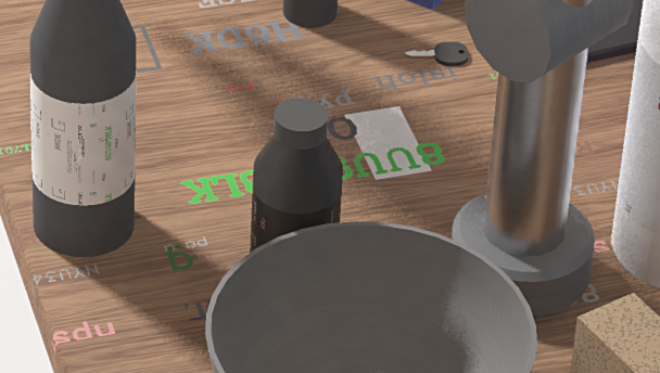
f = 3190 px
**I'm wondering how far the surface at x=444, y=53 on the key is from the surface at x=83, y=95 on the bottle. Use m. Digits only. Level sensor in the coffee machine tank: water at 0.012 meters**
0.32

